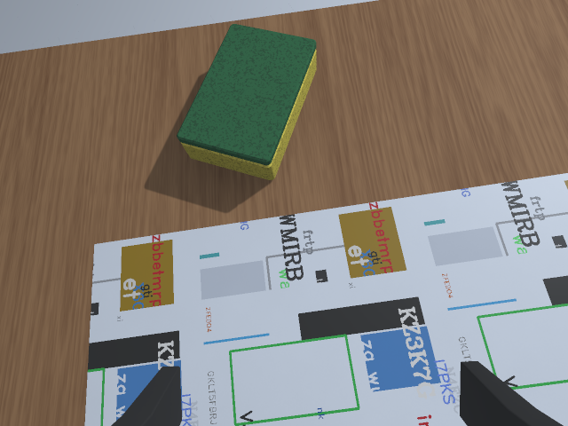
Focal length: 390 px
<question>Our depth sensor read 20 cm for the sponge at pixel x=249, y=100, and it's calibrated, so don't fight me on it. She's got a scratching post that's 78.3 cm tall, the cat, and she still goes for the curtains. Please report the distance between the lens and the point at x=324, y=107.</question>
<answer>22.2 cm</answer>
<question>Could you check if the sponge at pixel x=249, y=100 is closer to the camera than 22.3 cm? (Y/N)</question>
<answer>Y</answer>
